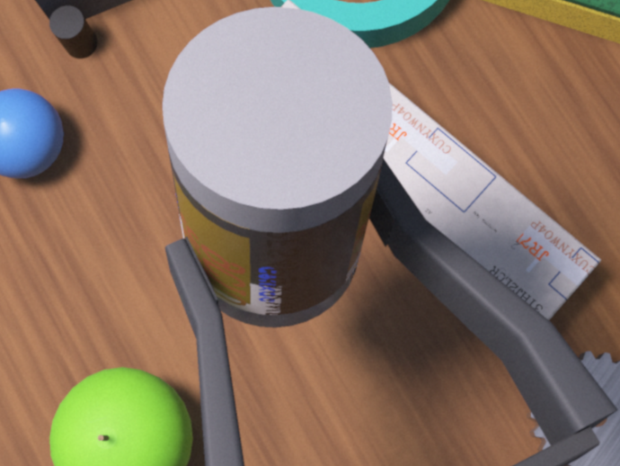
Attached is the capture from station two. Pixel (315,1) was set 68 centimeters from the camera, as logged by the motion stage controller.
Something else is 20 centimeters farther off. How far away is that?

Going by the figure you gave, it's 88 centimeters.

